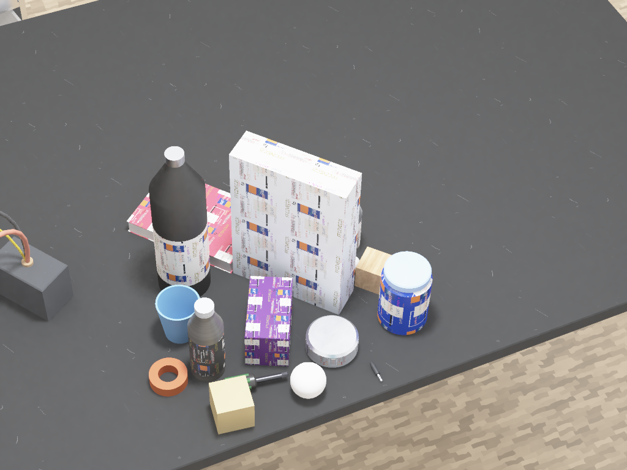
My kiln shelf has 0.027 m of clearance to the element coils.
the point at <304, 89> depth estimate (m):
2.6
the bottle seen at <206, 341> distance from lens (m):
2.1
